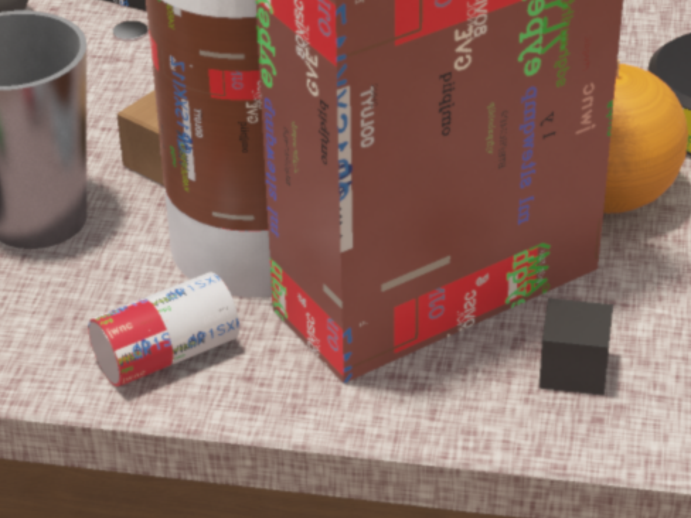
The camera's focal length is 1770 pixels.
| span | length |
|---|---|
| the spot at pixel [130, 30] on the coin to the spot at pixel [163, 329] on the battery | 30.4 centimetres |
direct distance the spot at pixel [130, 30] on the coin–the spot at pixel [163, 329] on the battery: 30.4 centimetres.
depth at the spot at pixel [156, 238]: 89.1 centimetres.
